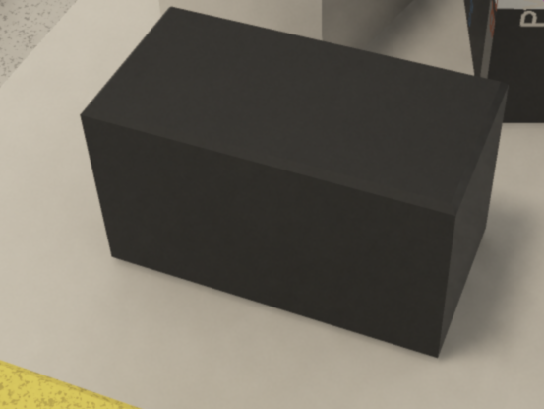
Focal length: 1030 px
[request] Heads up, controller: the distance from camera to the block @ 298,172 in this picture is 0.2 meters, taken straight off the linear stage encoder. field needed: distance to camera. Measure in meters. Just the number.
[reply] 0.2
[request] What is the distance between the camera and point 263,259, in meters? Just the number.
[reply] 0.22
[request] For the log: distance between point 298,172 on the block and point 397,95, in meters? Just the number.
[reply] 0.03
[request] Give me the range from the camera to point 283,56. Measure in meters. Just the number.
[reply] 0.22
